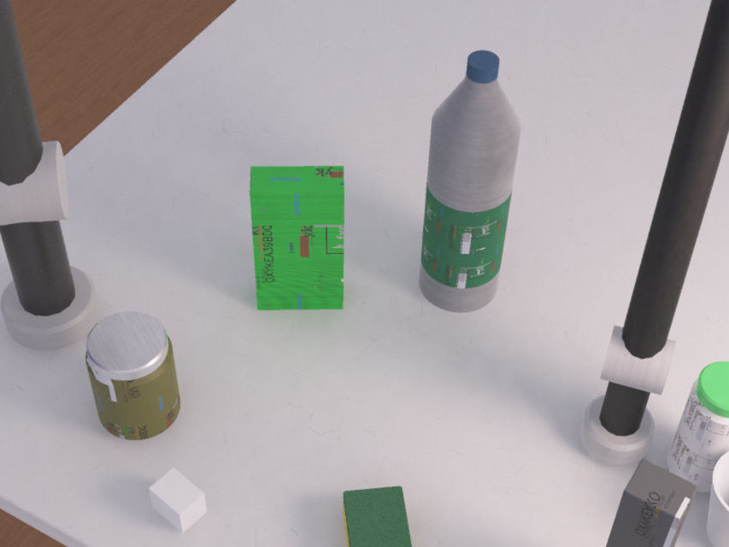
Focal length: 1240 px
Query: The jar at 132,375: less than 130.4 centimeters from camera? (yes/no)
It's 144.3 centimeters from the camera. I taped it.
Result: no
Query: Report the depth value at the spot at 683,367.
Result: roughly 163.5 centimeters
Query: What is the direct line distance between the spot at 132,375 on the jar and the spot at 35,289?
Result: roughly 22.3 centimeters
